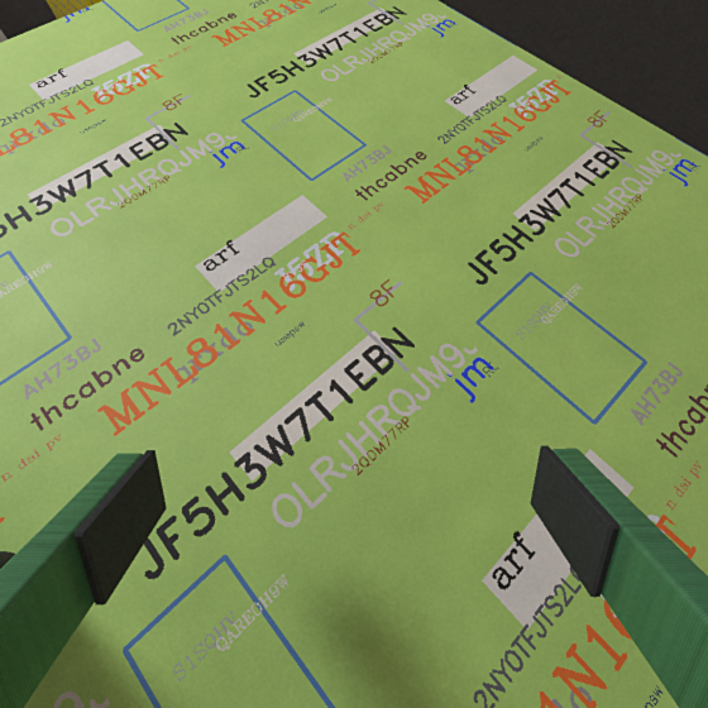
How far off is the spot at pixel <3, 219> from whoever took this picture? ~172 mm
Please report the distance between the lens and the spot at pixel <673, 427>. ~139 mm
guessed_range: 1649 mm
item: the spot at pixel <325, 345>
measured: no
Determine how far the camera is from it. ~150 mm
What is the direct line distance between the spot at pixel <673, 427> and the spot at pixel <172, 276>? ~205 mm
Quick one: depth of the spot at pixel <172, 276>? ~162 mm
